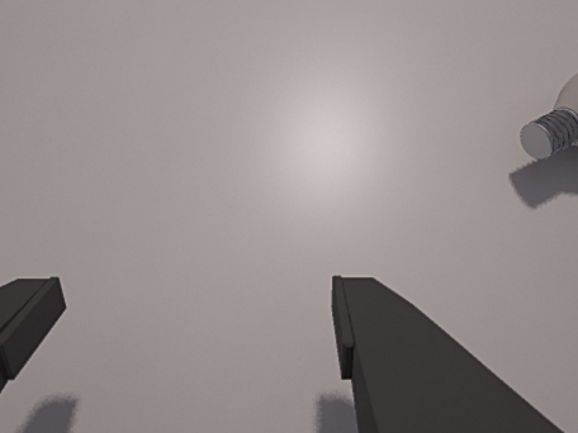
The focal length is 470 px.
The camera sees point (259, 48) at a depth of 7 in.
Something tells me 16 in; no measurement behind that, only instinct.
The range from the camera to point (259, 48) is 7 in.
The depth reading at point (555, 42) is 7 in.
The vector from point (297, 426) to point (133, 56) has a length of 5 in.
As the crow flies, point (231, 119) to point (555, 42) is 5 in.
